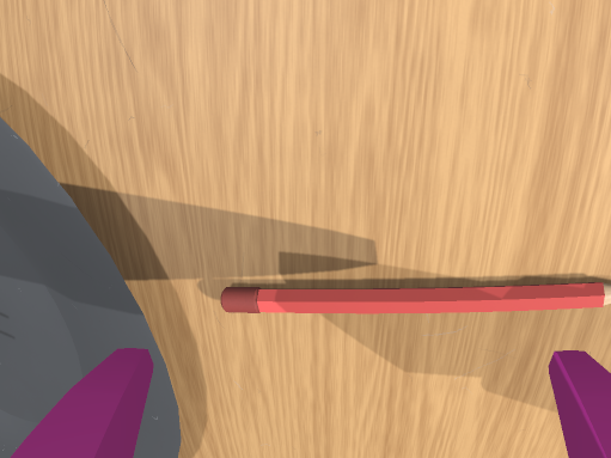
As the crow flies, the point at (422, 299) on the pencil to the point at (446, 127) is 5.1cm.
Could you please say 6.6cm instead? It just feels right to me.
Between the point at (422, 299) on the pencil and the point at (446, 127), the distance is 5.1cm.
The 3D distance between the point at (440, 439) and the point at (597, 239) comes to 10.1cm.
